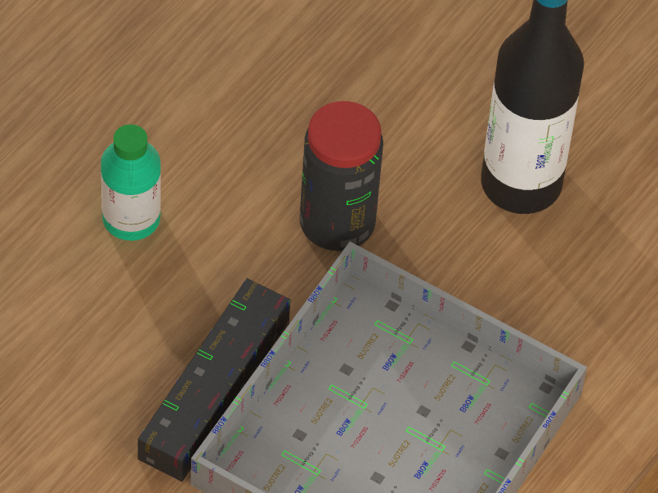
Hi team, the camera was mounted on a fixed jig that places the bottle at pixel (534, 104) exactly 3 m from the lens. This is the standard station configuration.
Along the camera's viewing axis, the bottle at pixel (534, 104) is 3 m out.
